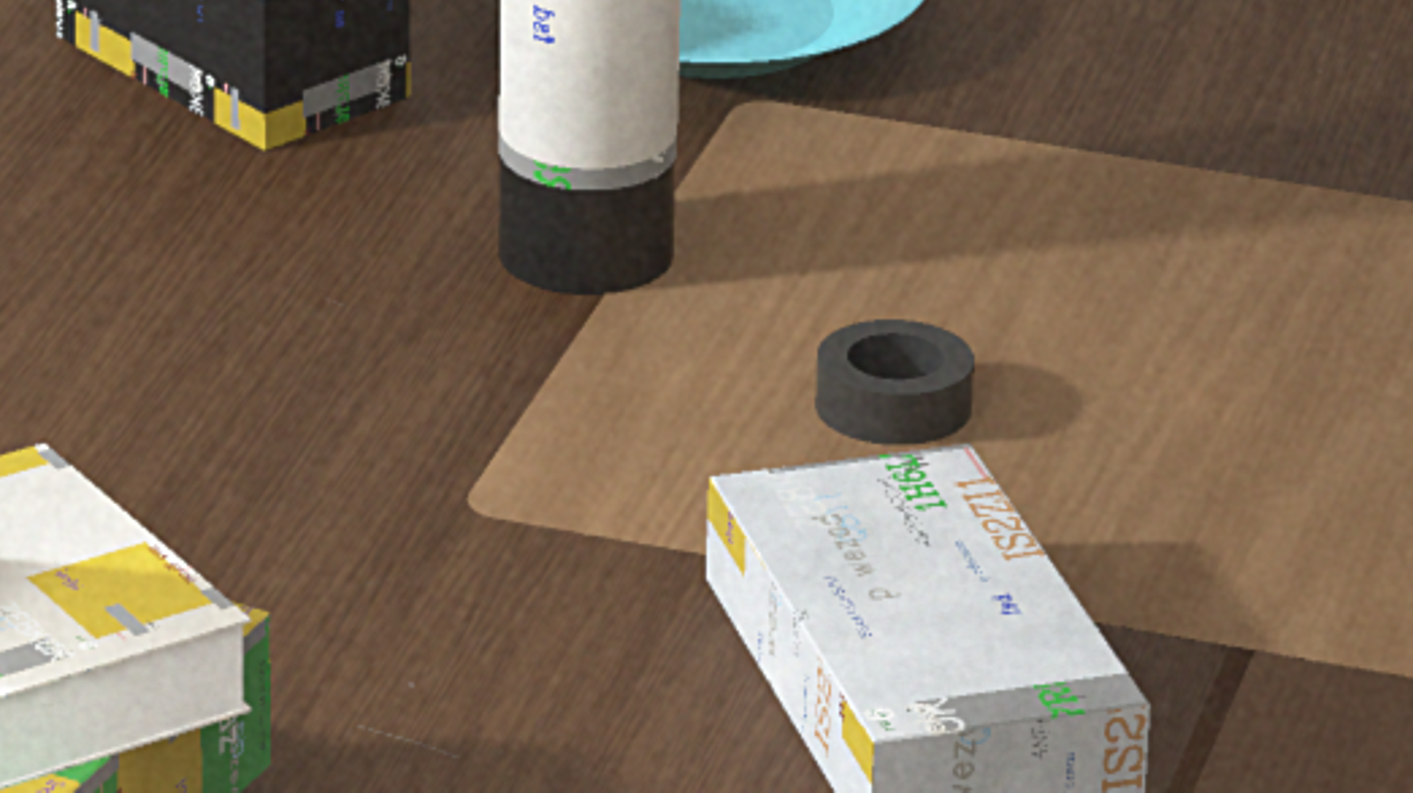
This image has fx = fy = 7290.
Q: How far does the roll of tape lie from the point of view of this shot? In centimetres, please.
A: 237
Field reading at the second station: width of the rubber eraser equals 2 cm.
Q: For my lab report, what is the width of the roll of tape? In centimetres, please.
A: 5
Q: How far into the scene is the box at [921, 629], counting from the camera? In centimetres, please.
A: 220
